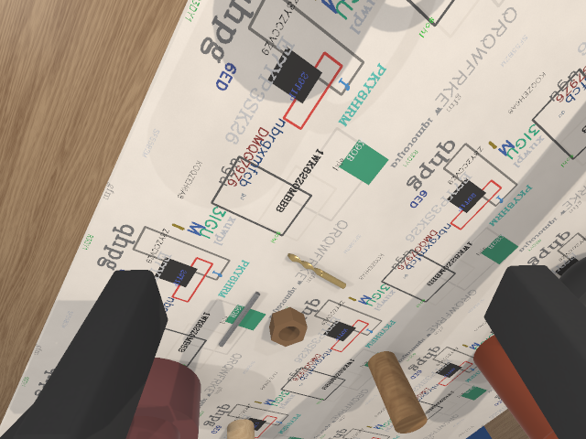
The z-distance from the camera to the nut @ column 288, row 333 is 33.4 centimetres.
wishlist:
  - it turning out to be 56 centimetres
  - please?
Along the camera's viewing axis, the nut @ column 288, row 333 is 33.4 centimetres out.
